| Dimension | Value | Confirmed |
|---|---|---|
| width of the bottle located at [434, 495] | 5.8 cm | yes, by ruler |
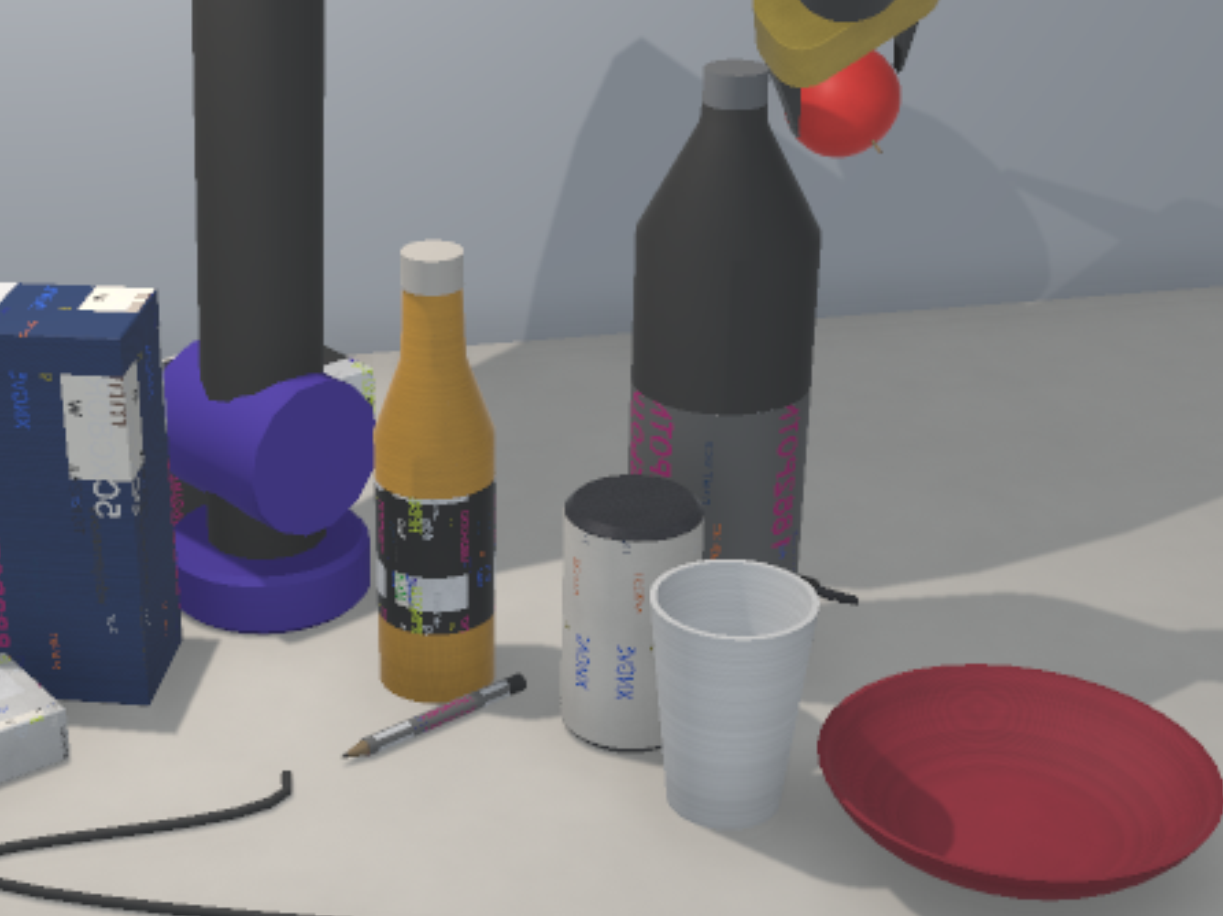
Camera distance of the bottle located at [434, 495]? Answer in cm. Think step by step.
Real size ≈ 5.8 cm (as stated)
Edge pixels: (374, 473), (494, 473)
Size in the image = 494 − 374 = 120 px
Focal length ≈ 2140 px
Distance from the camera = focal length × real size / size in the image = 2140 × 5.8 / 120 = 103.4 cm
